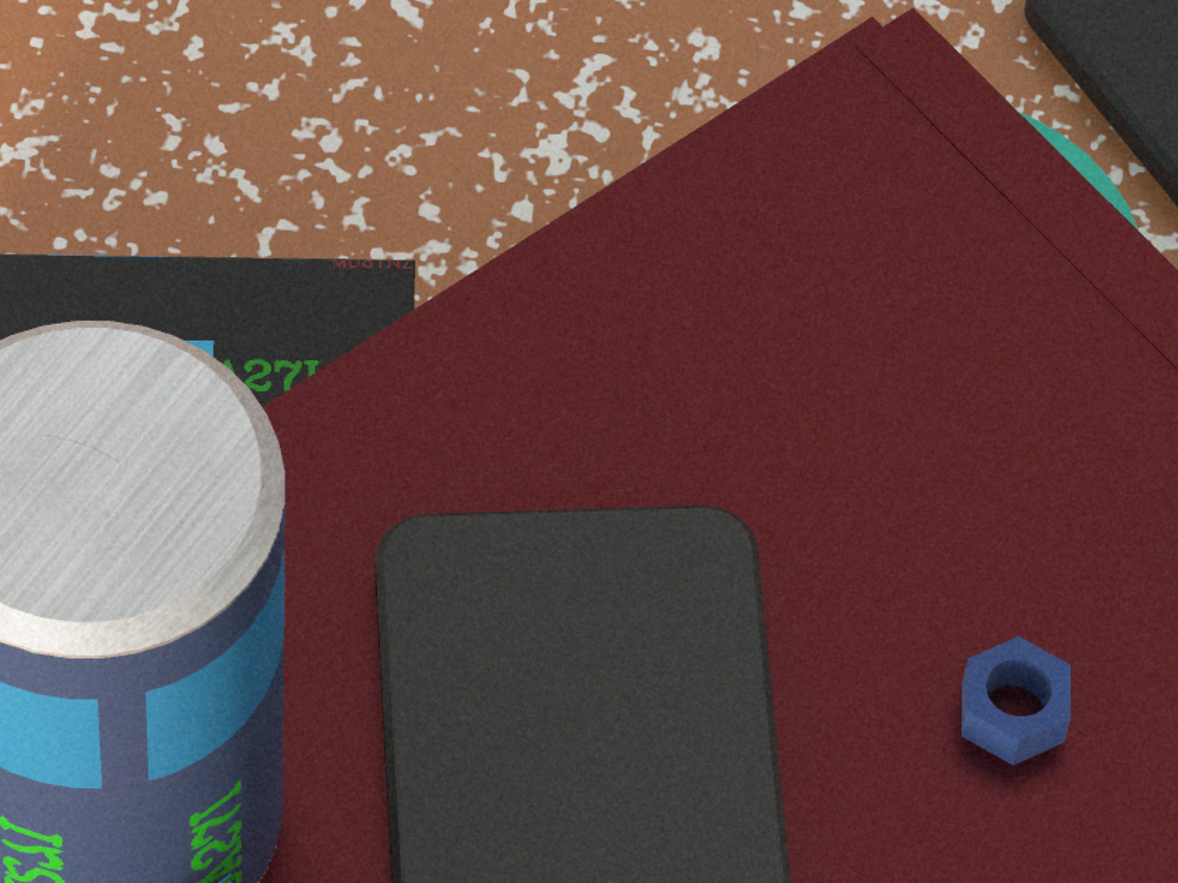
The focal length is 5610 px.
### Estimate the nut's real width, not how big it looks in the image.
2 cm.

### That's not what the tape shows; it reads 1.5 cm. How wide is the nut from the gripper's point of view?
1.5 cm.

